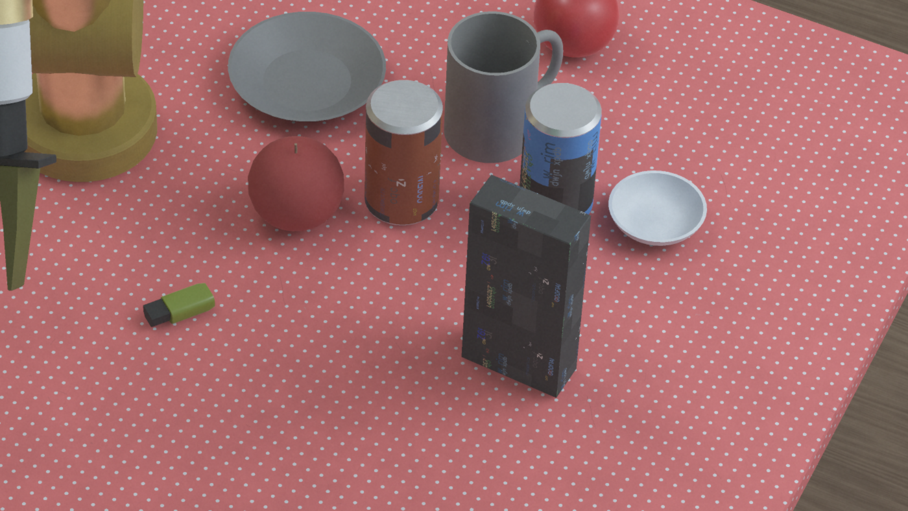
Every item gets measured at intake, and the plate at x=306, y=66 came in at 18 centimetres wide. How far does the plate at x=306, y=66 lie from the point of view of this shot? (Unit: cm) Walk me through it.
Actual span = 18.0 cm (from the question)
Edges: (228, 66), (385, 66)
Apparent span = 385 - 228 = 157 px
Focal length ≈ 3080 px
Depth = focal length · actual span / apparent span = 3080 · 18.0 / 157 = 353.1 cm
